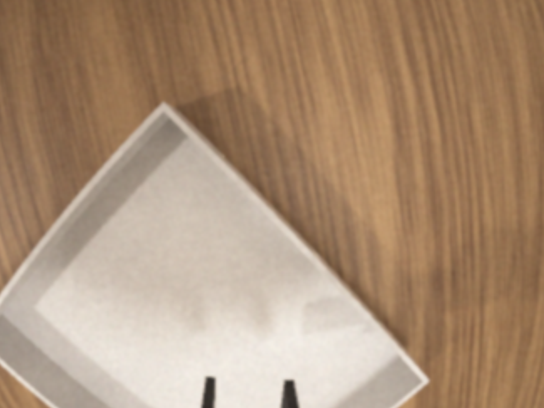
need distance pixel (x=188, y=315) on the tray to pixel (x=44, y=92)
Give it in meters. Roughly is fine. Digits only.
0.11
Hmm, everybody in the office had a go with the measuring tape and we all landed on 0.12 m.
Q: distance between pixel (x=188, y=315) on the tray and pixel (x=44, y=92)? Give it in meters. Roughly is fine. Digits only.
0.12
